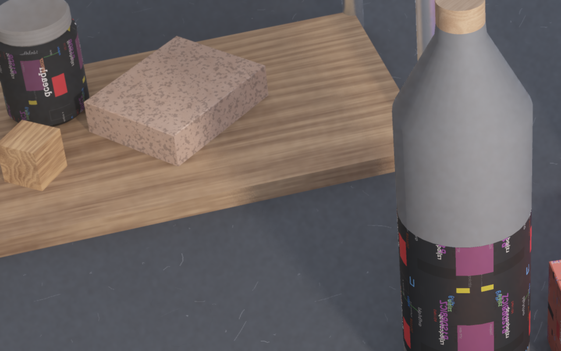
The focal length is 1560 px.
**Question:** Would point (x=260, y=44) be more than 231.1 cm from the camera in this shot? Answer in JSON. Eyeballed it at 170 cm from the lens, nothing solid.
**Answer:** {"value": false}

